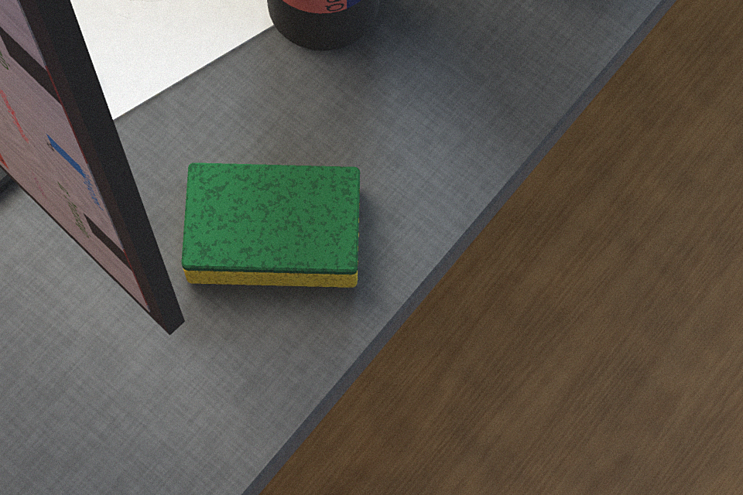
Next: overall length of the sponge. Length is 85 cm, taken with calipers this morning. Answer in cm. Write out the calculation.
85 cm can't be right, so I'll go by the picture.
Distance ≈ 70.8 cm
Opposite edges: (184, 222), (358, 227)
Span in pixels = sqrt((358 - 184)^2 + (227 - 222)^2) = 174 px
Focal length ≈ 1450 px
Actual span = distance * span in pixels / focal length = 70.8 * 174 / 1450 = 8.5 cm
